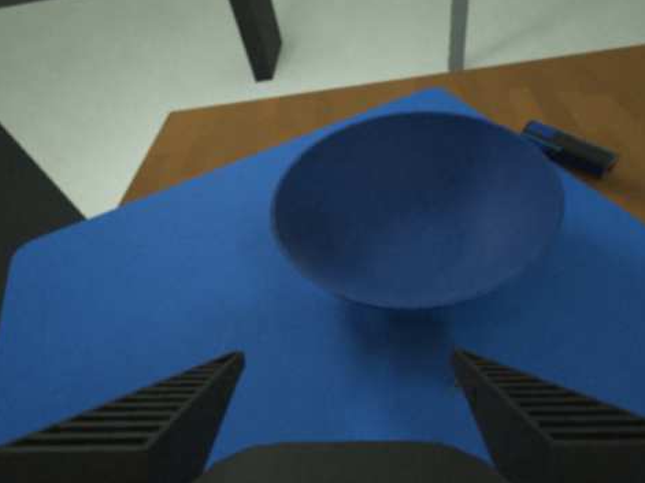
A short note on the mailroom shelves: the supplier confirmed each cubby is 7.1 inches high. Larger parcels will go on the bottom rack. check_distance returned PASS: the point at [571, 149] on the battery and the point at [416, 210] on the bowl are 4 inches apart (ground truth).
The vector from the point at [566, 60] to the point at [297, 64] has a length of 63.8 inches.
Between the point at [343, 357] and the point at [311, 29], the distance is 85.9 inches.
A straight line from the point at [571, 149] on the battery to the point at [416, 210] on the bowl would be 4 inches long.
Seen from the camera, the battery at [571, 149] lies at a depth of 9.2 inches.
